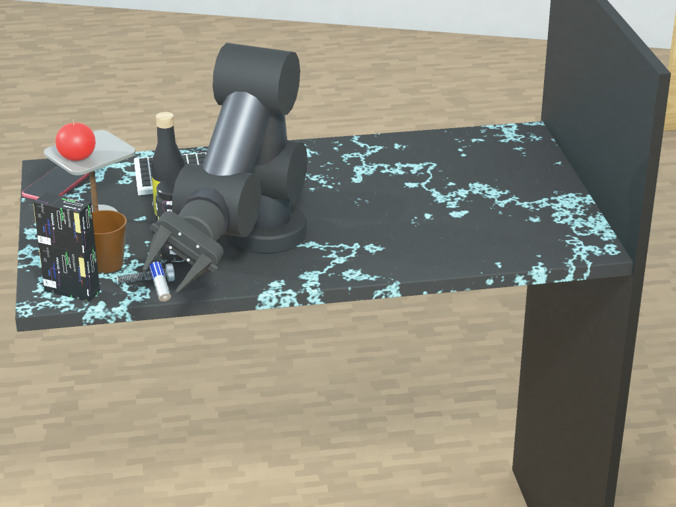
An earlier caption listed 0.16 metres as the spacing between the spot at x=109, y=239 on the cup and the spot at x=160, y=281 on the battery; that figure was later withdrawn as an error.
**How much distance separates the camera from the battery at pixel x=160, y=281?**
2.15 metres or so.

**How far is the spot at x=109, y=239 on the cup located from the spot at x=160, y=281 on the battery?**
My estimate is 0.33 metres.

